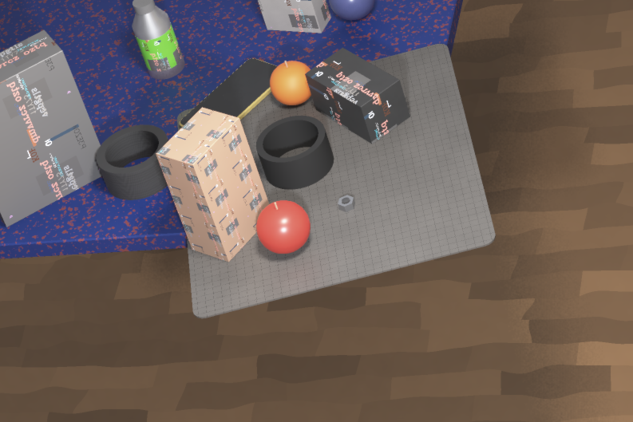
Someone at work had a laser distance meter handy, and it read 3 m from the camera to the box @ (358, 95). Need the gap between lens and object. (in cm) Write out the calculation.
Distance from the camera = 300.0 cm (your figure)
So the depth is 300.0 cm.
